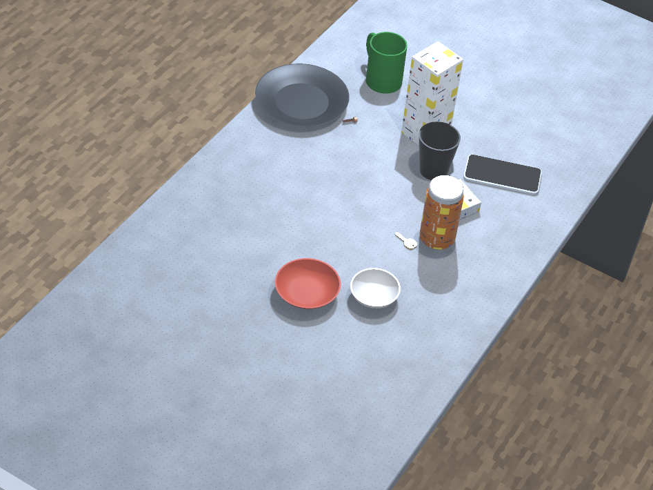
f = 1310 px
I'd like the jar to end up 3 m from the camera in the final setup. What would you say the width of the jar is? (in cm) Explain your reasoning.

Depth ≈ 242.6 cm
Edges: (423, 208), (459, 215)
Span in pixels = √((459 − 423)² + (215 − 208)²) = 37 px
True span = depth × span in pixels / focal length = 242.6 × 37 / 1310 = 6.9 cm
